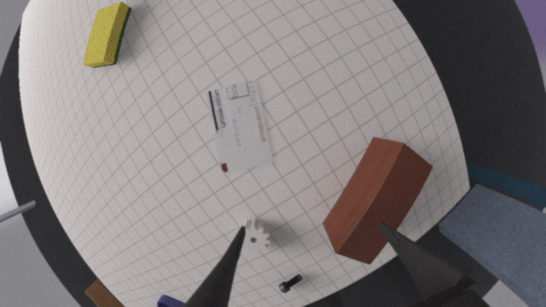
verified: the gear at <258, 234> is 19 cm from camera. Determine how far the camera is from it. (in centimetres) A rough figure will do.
19 cm
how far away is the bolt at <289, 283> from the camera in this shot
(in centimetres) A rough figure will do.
About 21 cm
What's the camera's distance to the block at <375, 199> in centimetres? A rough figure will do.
About 14 cm
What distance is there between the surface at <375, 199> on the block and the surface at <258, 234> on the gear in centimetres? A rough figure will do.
About 12 cm
